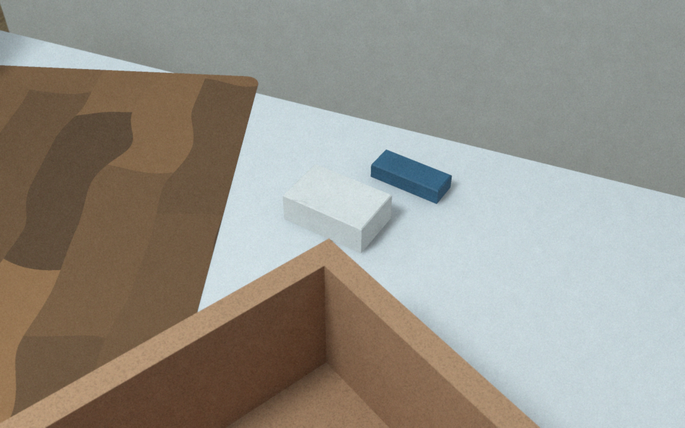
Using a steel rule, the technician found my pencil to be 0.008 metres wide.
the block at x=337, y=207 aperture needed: 0.039 metres
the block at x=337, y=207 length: 0.06 metres
